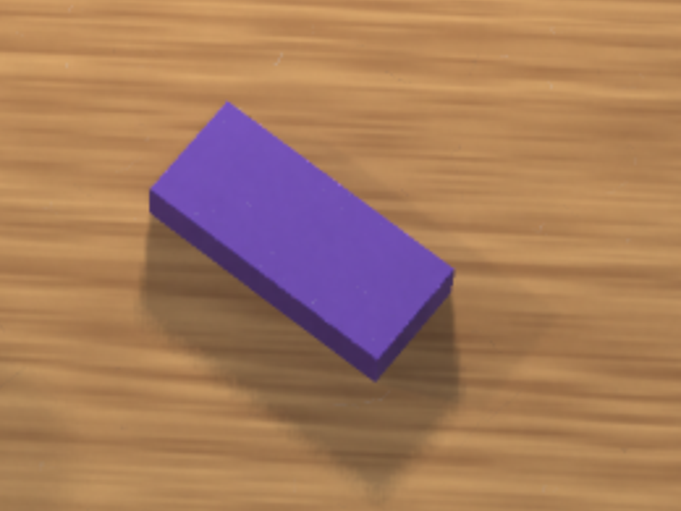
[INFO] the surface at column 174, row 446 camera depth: 1.5 meters
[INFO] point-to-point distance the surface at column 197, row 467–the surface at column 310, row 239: 0.1 meters
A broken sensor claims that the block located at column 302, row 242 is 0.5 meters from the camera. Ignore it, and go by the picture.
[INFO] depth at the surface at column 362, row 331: 1.5 meters
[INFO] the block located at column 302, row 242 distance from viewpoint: 1.5 meters
